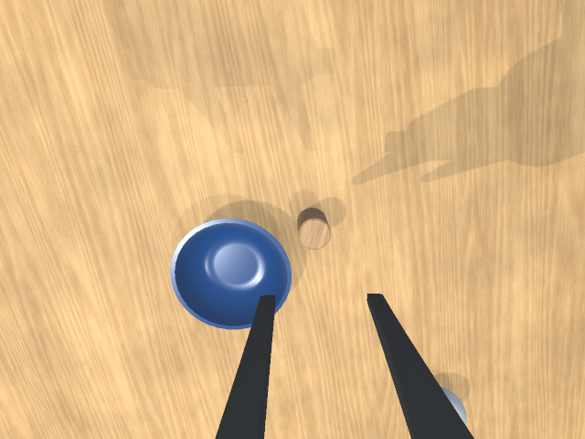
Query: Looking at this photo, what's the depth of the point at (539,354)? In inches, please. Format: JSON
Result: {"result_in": 12.1}
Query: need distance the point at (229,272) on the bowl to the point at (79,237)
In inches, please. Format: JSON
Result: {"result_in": 4.5}
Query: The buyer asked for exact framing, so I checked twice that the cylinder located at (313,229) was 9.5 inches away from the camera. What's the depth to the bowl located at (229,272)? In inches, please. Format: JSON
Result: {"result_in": 11}
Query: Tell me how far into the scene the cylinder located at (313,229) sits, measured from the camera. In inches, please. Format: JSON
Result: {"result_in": 9.5}
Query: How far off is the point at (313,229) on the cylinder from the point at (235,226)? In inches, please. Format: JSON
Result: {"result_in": 2.3}
